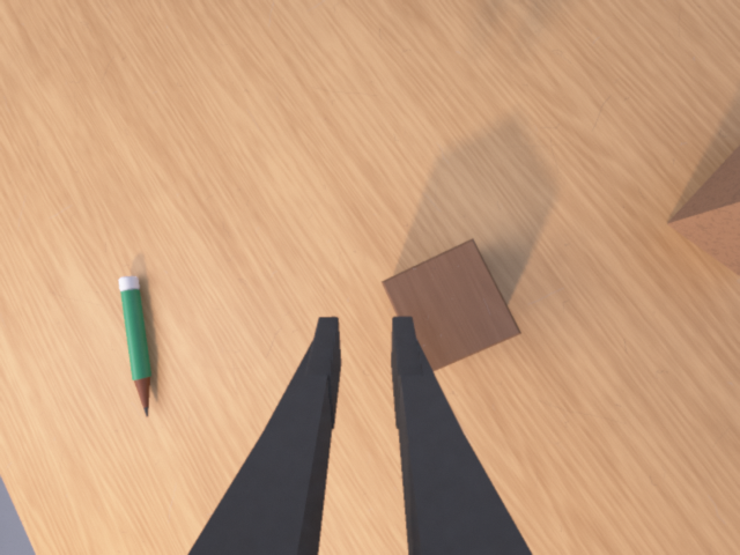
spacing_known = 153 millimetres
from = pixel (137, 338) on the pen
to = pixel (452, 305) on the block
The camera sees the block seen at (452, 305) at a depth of 113 millimetres.
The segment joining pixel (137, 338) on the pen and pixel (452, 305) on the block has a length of 153 millimetres.
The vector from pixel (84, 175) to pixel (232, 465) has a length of 175 millimetres.
